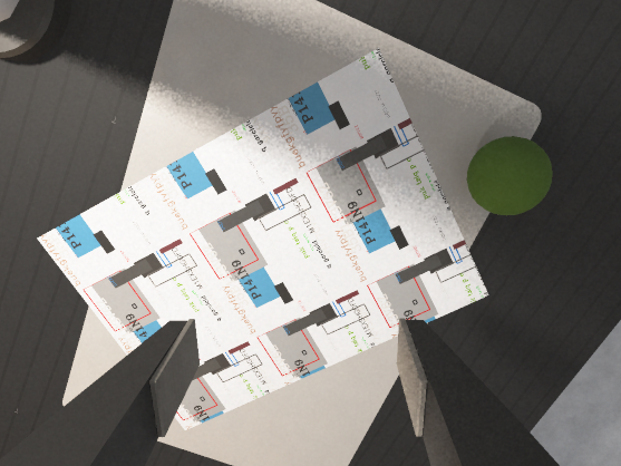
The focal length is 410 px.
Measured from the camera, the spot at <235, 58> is 28.8 centimetres away.
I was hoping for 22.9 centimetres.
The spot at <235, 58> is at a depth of 28.8 centimetres.
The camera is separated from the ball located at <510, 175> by 25.3 centimetres.
